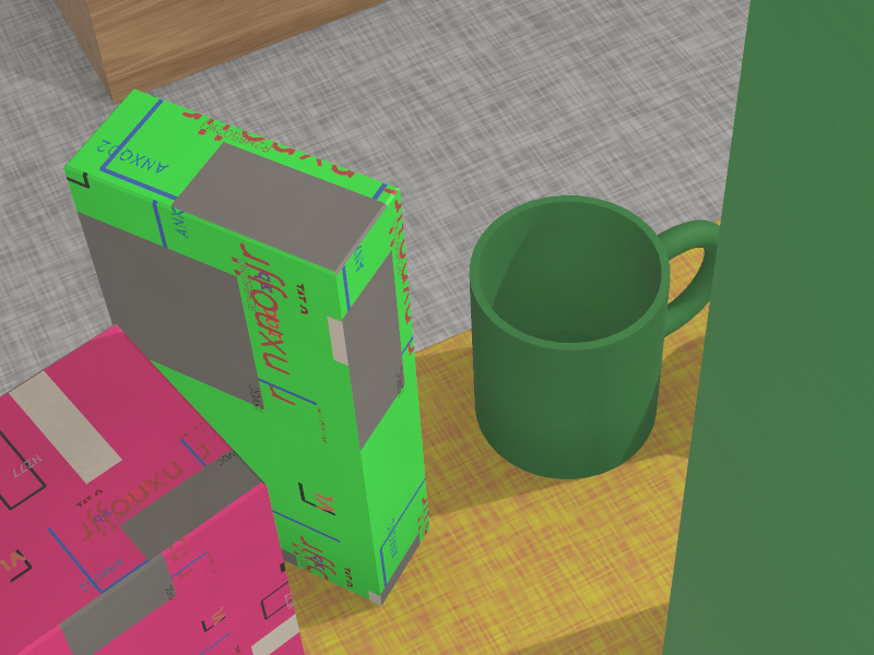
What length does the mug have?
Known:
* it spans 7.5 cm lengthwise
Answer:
7.5 cm
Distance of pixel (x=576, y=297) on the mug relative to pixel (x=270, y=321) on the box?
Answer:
~13.6 cm
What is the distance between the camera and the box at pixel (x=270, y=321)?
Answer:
~35.8 cm
